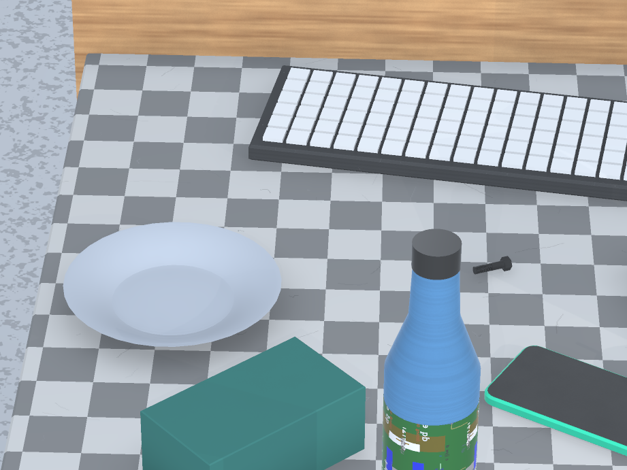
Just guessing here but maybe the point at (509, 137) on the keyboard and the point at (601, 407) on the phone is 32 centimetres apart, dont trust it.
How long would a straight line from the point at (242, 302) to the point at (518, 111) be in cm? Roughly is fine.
33
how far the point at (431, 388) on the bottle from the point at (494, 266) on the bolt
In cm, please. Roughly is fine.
36
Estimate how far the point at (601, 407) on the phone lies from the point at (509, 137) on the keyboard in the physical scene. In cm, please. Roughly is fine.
34
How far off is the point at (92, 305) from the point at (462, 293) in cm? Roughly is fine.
27
